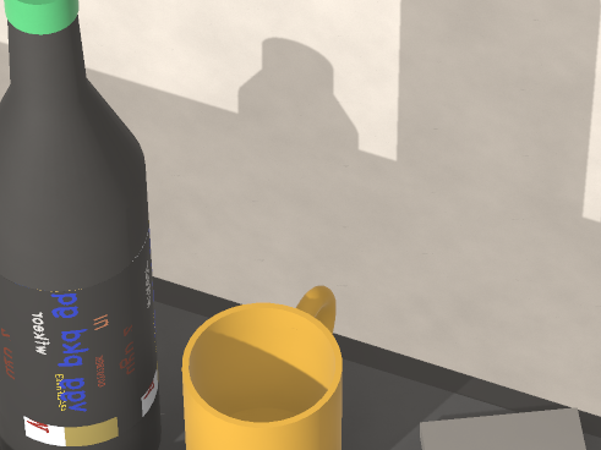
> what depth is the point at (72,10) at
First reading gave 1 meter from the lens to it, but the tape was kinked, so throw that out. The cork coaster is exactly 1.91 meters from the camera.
Approximately 1.37 meters.
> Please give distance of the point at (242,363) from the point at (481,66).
Approximately 0.34 meters.
